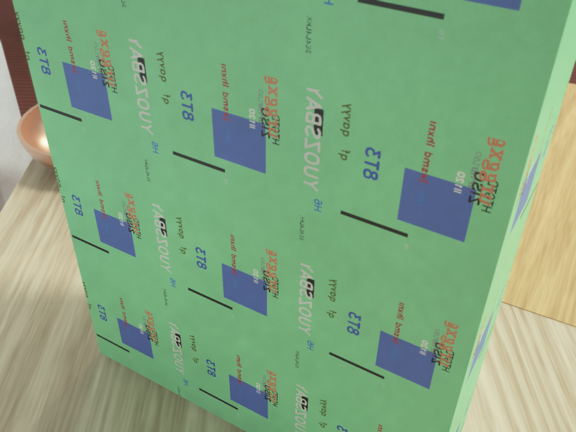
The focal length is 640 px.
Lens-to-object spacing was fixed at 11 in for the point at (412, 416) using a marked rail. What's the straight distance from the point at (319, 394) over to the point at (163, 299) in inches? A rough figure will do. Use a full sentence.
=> Taking depth into account, the point at (319, 394) and the point at (163, 299) are 4 in apart.
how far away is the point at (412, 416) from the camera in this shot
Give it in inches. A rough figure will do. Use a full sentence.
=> In camera coordinates, the point at (412, 416) has a depth of 11 in.
